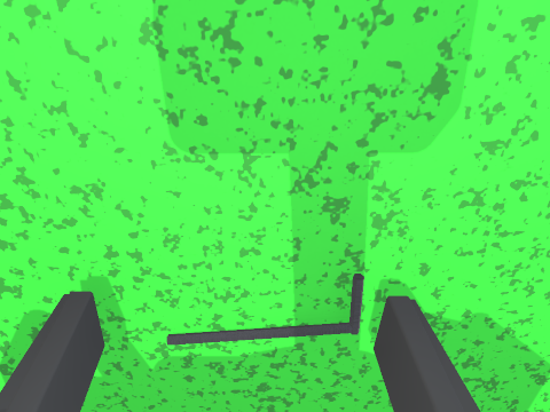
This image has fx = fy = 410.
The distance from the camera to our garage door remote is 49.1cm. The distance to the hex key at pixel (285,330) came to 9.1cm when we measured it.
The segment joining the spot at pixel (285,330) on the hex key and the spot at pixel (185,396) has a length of 3.5cm.
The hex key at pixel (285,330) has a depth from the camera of 9.1cm.
